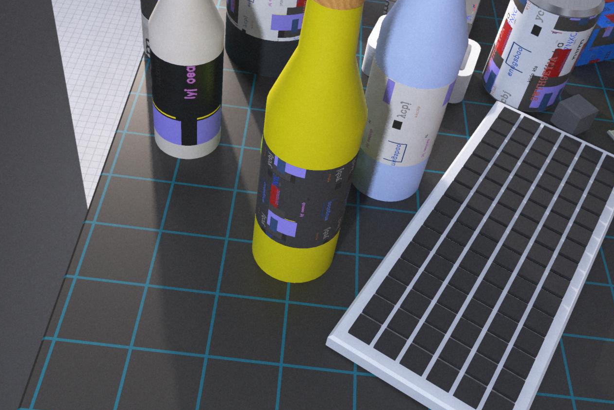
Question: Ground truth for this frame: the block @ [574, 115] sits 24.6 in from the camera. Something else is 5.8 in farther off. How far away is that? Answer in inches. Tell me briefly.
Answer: Going by the figure you gave, it's 30.4 in.

